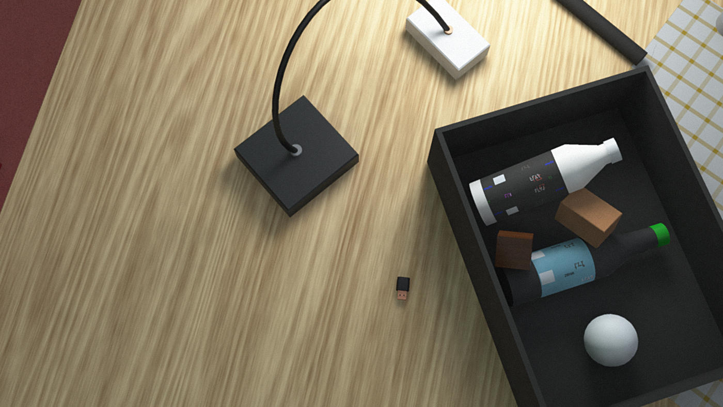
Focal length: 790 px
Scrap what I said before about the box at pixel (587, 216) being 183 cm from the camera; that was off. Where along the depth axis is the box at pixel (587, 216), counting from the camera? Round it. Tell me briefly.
Depth: 100 cm.
